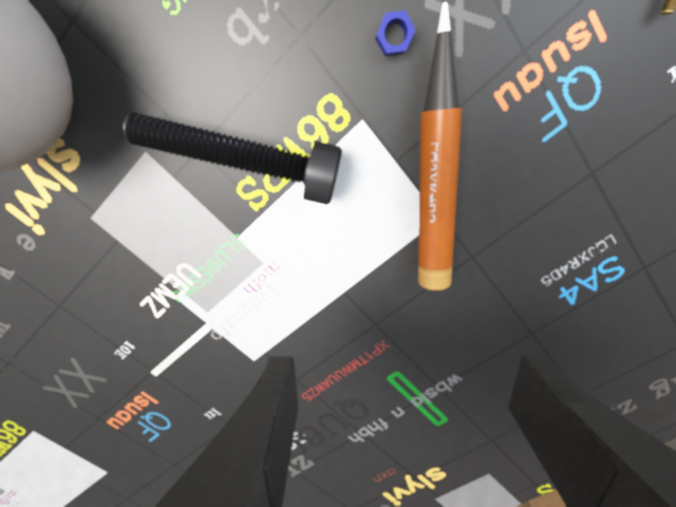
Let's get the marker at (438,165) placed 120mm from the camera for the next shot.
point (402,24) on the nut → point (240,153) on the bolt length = 61mm
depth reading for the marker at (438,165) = 93mm
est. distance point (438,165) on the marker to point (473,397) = 117mm
